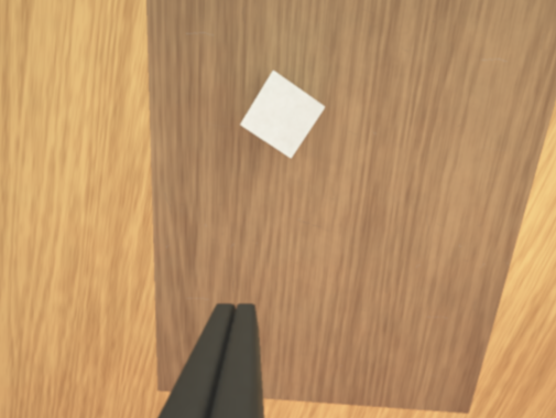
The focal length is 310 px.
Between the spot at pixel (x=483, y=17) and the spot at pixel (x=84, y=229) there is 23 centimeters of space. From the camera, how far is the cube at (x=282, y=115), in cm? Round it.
Depth: 13 centimeters.
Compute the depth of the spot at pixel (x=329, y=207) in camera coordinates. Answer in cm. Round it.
It's 17 centimeters away.
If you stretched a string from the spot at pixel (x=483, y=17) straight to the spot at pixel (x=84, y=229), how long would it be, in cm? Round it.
According to the information above, 23 centimeters.
